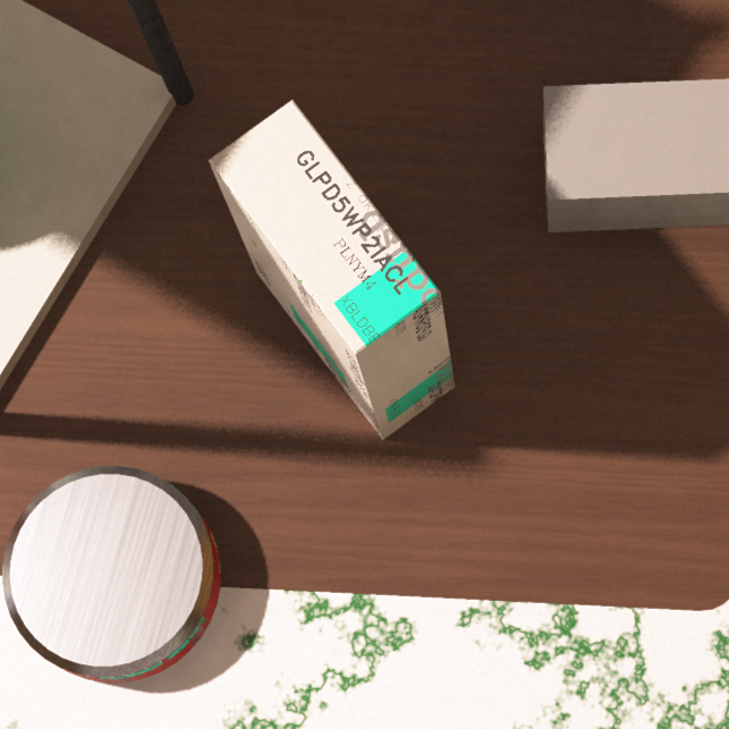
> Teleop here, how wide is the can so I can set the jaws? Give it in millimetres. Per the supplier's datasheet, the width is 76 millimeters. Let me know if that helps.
The span of the can from edge to edge is 76 millimeters.
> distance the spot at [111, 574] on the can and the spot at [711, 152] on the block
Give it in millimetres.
The segment joining the spot at [111, 574] on the can and the spot at [711, 152] on the block has a length of 257 millimeters.
